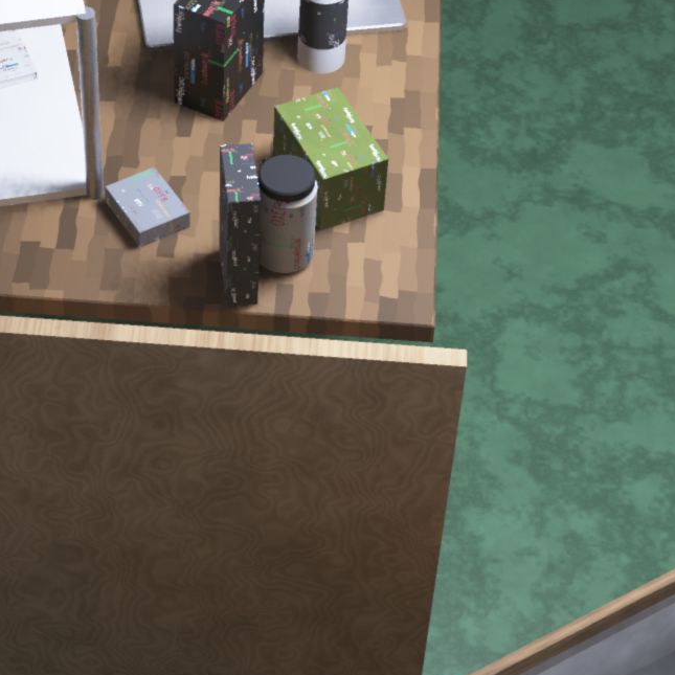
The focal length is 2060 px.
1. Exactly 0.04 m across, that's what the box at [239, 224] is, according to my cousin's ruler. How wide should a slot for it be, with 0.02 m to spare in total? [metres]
That comes to 0.06 m.
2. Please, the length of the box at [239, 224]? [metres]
0.17 m end to end.
